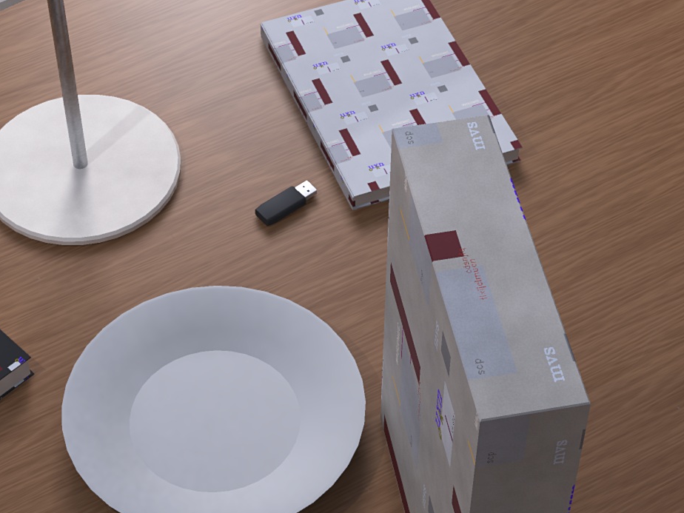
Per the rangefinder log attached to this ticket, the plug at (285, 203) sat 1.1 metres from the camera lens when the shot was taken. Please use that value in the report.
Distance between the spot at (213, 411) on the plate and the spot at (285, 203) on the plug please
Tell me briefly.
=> 0.157 metres
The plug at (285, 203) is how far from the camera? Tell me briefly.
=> The answer is 1.1 metres.
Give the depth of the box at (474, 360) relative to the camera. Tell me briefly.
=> It's 0.74 metres away.
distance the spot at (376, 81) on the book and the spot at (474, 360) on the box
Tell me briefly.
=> Straight line: 0.45 metres.
